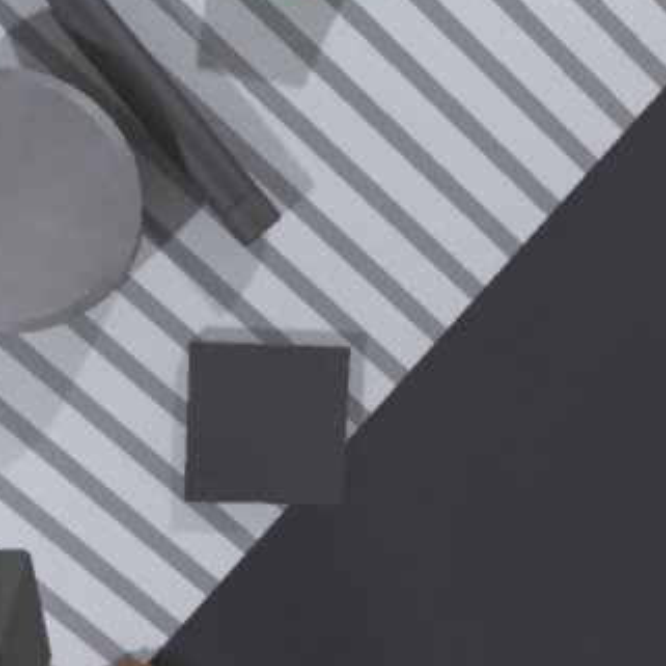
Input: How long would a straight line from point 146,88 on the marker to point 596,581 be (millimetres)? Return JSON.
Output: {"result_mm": 251}
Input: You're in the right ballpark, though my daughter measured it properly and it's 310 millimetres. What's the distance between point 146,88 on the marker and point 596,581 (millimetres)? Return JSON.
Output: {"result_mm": 310}
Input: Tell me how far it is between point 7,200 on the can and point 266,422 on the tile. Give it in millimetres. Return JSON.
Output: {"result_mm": 146}
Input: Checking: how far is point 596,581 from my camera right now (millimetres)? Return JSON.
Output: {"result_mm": 470}
